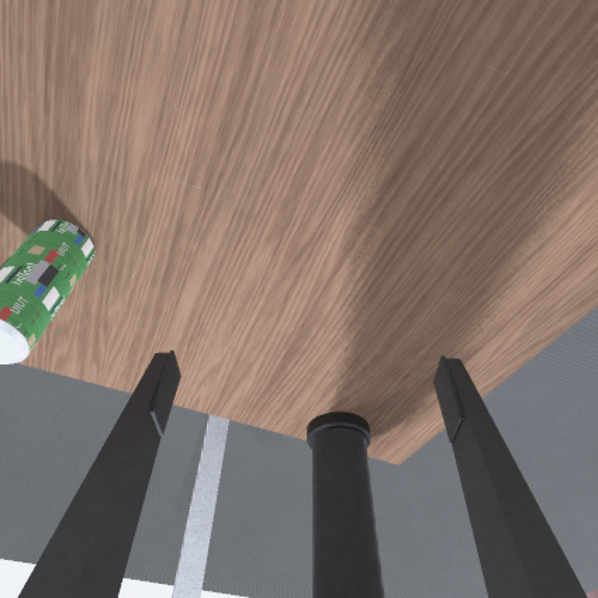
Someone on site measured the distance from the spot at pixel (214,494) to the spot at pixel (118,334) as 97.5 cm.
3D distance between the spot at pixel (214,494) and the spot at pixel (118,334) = 97.5 cm.
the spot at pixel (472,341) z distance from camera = 34.3 cm.
